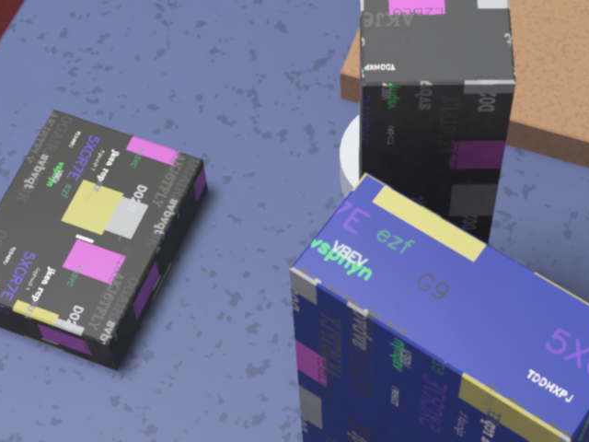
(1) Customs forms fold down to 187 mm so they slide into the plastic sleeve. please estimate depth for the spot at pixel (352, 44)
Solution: approximately 641 mm
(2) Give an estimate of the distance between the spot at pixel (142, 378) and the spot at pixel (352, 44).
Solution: approximately 170 mm
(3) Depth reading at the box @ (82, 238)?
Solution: approximately 591 mm
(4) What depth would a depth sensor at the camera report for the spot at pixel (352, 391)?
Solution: approximately 462 mm
